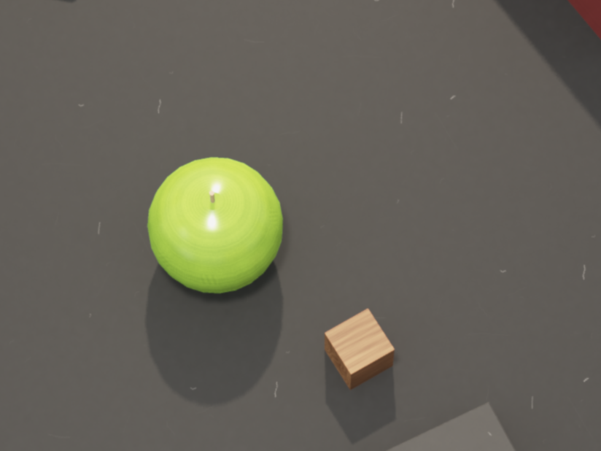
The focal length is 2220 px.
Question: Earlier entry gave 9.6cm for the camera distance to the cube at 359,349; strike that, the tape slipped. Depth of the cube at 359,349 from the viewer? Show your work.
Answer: True span ≈ 3.1 cm
Opposite edges: (333, 363), (384, 334)
Span in pixels = √((384 − 333)² + (363 − 334)²) = 59 px
Distance from the camera = focal length × true span ÷ span in pixels = 2220 × 3.1 ÷ 59 = 116.6 cm
